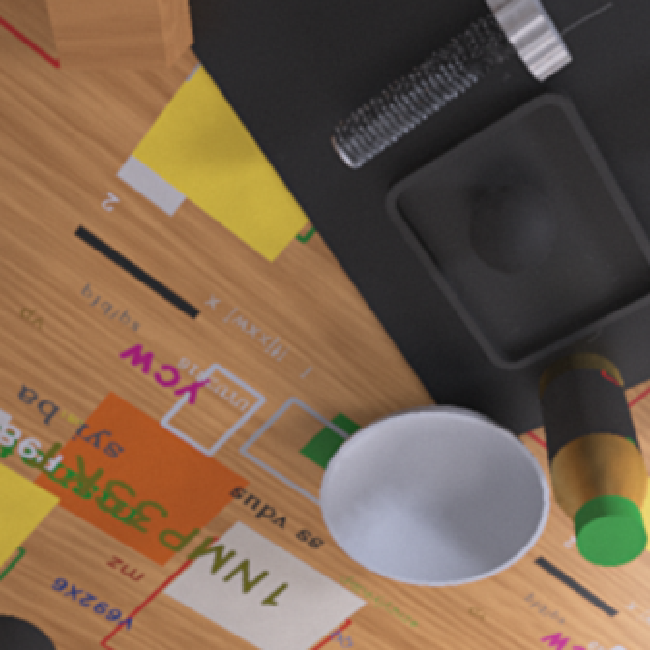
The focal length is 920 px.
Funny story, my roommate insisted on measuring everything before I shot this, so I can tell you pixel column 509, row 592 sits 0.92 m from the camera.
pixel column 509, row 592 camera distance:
0.92 m
